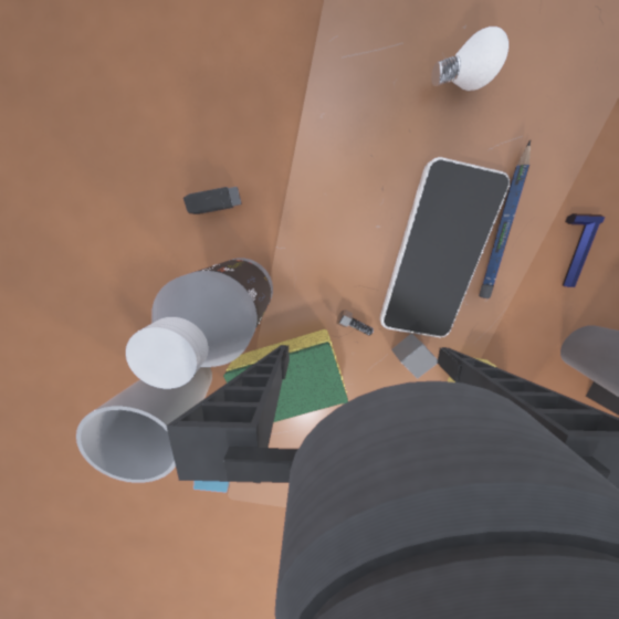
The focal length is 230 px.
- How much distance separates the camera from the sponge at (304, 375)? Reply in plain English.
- Maybe 22.5 centimetres.
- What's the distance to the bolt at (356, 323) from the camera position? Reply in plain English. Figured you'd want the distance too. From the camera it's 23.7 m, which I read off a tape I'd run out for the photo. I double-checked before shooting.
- I think there's been a mix-up: it looks like 23.7 centimetres, not 23.7 m.
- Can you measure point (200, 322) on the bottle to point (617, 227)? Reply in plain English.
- I get 37.9 centimetres.
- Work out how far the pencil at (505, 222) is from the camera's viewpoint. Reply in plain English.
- 21.3 centimetres.
